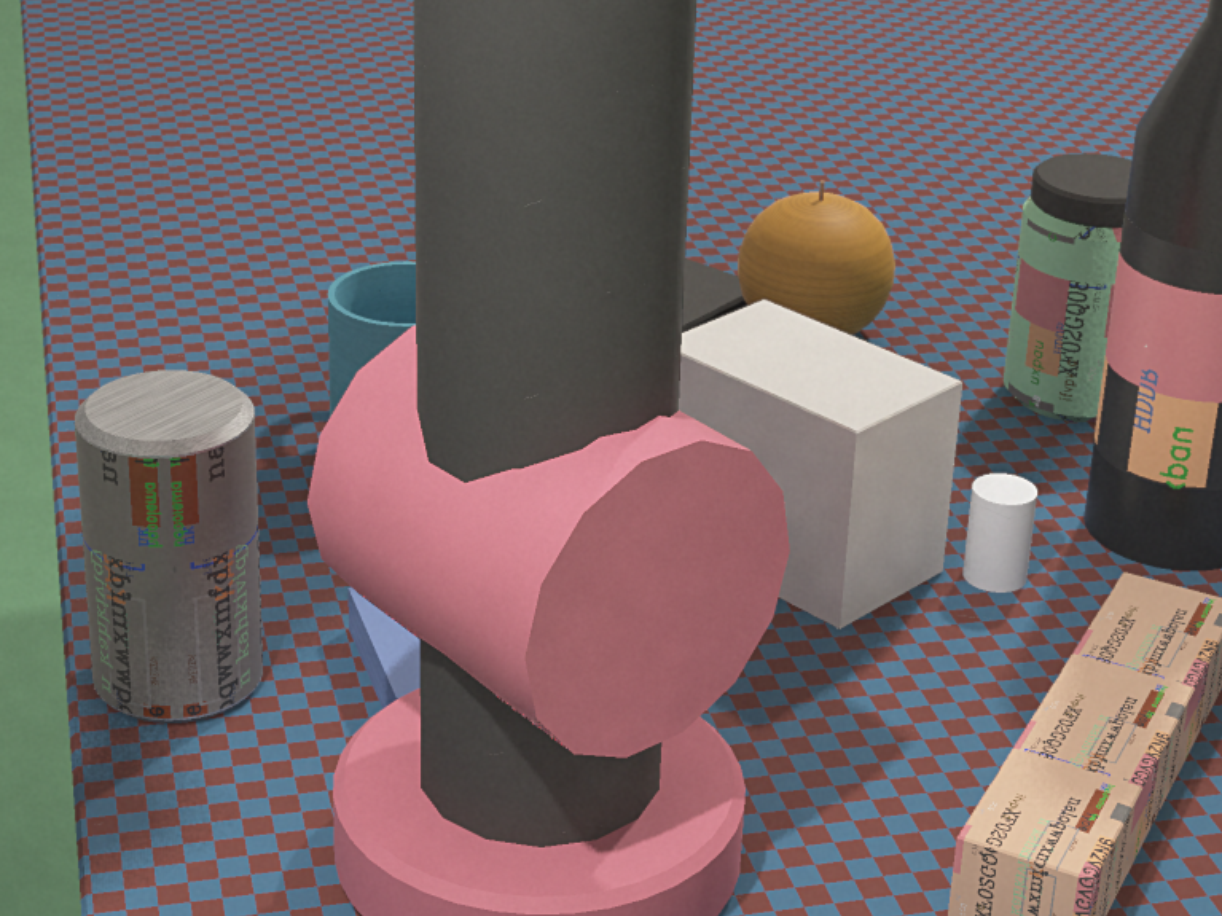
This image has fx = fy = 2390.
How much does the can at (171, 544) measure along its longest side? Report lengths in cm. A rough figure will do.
13 centimetres
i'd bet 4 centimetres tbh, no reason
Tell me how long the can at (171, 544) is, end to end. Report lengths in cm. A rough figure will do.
13 centimetres
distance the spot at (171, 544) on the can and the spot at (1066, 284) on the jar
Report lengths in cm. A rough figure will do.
47 centimetres
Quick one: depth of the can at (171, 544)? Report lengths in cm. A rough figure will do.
88 centimetres
